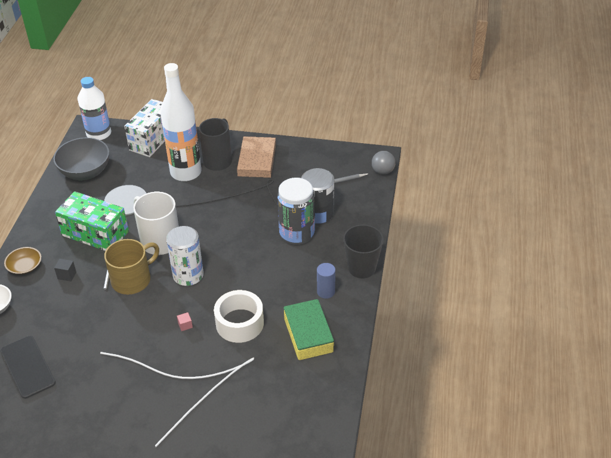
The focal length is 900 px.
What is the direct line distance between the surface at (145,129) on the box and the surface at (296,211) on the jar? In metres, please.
My estimate is 0.5 m.
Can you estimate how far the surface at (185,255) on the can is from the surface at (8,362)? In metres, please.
About 0.4 m.
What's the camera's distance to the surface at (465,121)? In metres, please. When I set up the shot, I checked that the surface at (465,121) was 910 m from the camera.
About 3.4 m, going by the photo. Is 910 m a typo?
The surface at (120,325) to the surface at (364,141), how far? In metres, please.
The distance is about 1.7 m.
